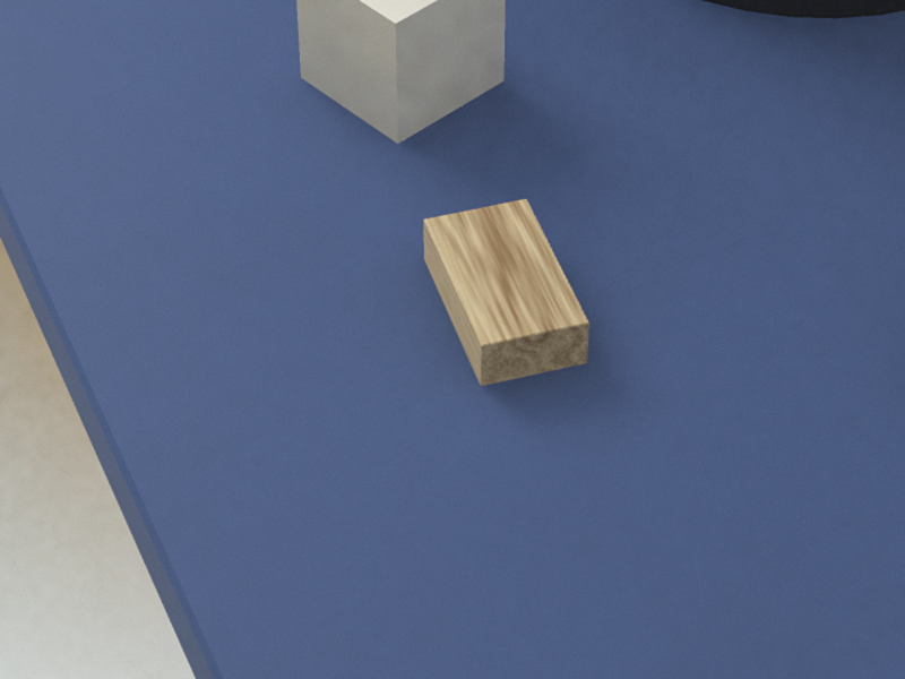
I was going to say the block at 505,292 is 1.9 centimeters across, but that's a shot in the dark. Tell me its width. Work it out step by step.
Distance from the camera ≈ 77.0 cm
Endpoints: (449, 316), (560, 267)
Apparent size = sqrt((560 - 449)^2 + (316 - 267)^2) = 121 px
Focal length ≈ 2410 px
Real size = distance from the camera * apparent size / focal length = 77.0 * 121 / 2410 = 3.9 cm
